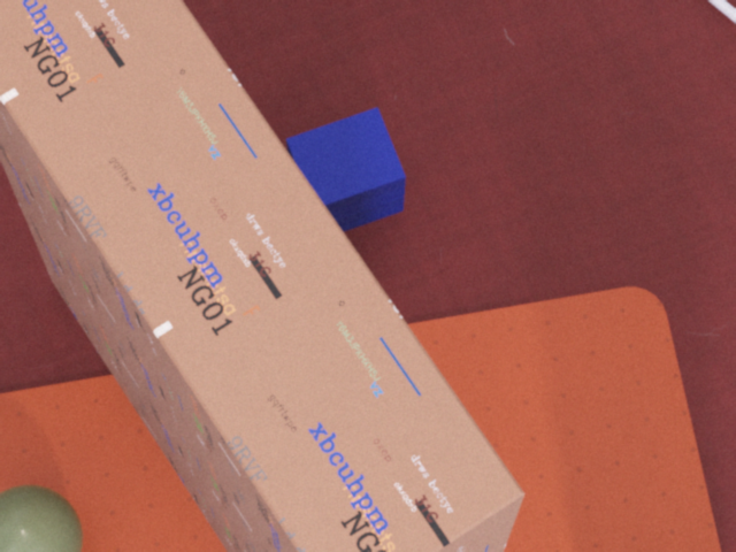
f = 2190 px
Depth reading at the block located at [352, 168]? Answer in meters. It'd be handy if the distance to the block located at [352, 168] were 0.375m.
0.834
